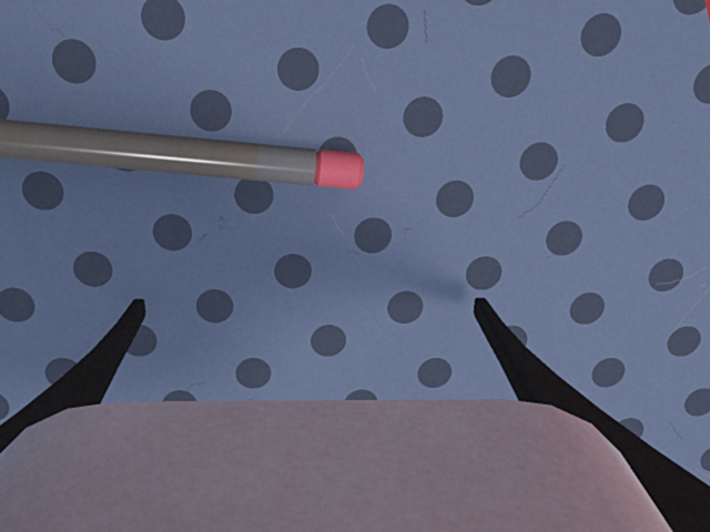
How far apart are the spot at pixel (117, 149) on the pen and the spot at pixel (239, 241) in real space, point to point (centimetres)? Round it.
3 centimeters
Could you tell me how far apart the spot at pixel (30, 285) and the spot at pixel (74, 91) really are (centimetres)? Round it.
4 centimeters
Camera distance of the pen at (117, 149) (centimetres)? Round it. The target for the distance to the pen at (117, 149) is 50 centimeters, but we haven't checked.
13 centimeters
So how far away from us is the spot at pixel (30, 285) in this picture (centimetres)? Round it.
14 centimeters
